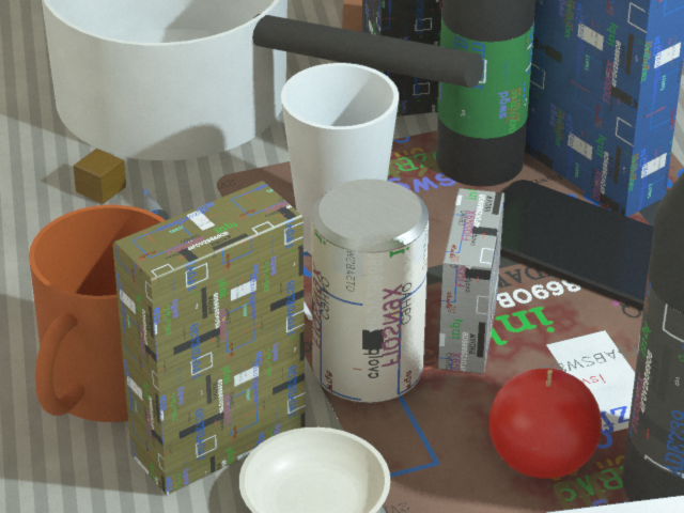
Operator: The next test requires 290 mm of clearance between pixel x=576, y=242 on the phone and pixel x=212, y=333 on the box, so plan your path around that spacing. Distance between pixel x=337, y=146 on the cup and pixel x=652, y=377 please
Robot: Around 266 mm
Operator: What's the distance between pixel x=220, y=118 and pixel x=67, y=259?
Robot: Around 214 mm
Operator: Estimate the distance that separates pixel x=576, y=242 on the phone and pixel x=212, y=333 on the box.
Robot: Around 312 mm
